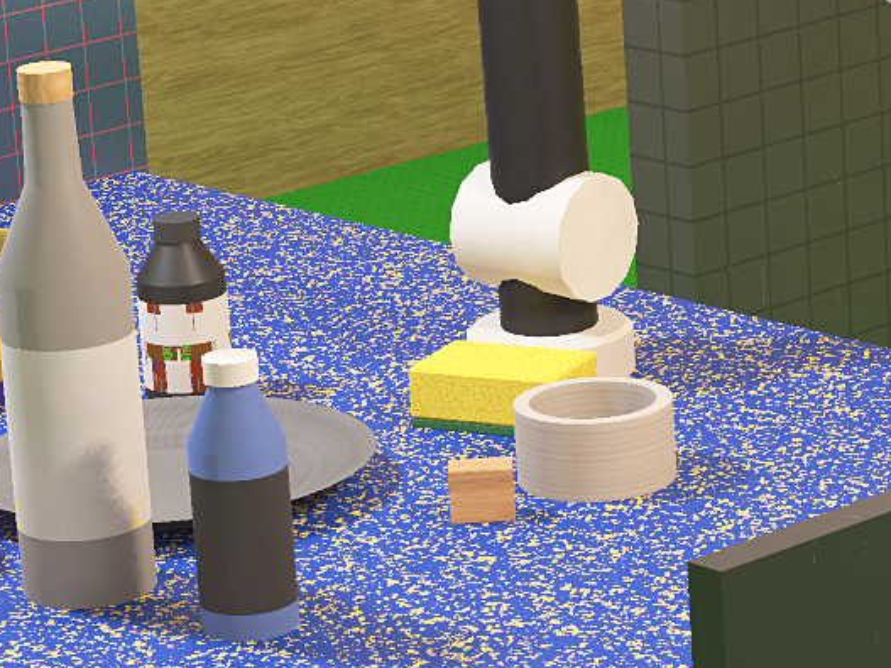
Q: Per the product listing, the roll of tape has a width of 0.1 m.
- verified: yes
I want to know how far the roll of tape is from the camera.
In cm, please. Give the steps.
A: Physical size = 10.0 cm (your figure)
Opposite edges: (516, 443), (673, 435)
Size in the image = √((673 - 516)² + (443 - 435)²) = 157 px
Focal length ≈ 4580 px
Distance from the camera = focal length × physical size / size in the image = 4580 × 10.0 / 157 = 291.7 cm
